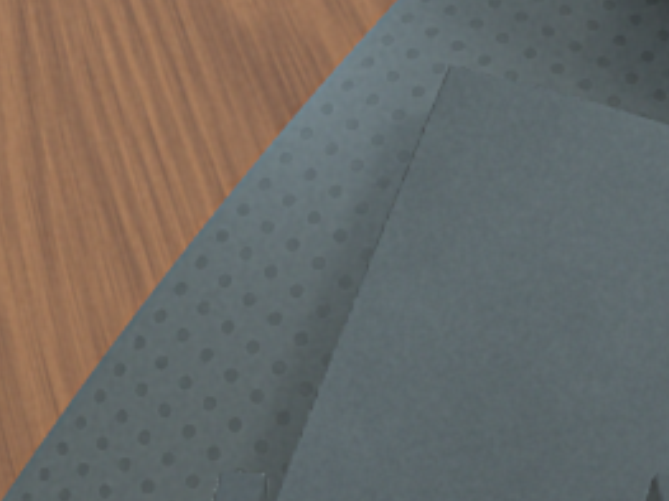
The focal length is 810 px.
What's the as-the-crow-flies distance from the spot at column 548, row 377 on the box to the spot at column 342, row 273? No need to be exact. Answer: 6 centimeters.
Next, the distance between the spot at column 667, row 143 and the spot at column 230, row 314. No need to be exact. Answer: 12 centimeters.
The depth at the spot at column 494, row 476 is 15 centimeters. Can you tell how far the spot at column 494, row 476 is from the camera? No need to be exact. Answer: 15 centimeters.
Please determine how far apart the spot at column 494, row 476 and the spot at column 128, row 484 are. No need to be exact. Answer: 9 centimeters.
